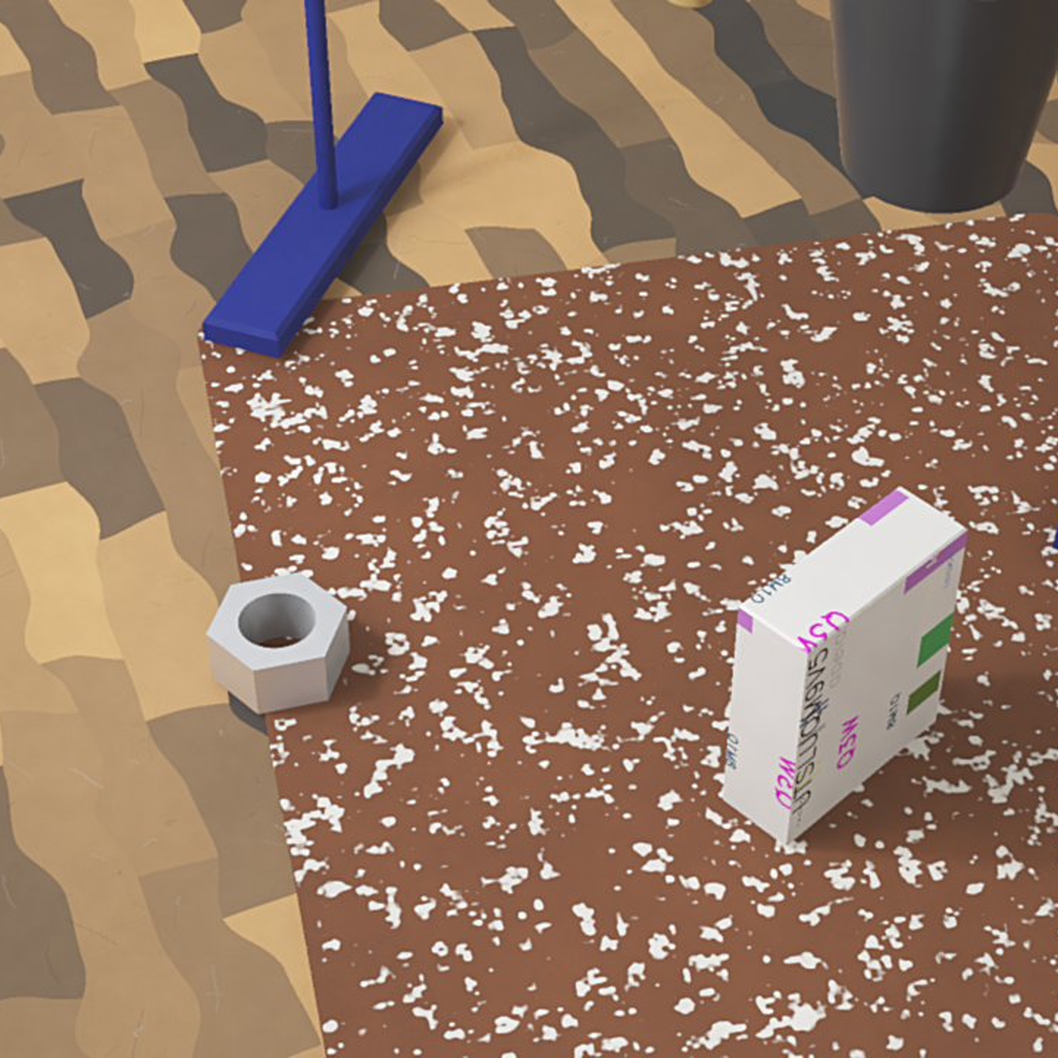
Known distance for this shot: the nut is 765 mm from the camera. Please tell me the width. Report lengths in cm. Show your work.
Distance ≈ 76.5 cm (given)
Opposite edges: (209, 656), (347, 630)
Apparent span = √((347 − 209)² + (656 − 630)²) = 140 px
Focal length ≈ 2450 px
Real span = distance × apparent span / focal length = 76.5 × 140 / 2450 = 4.4 cm
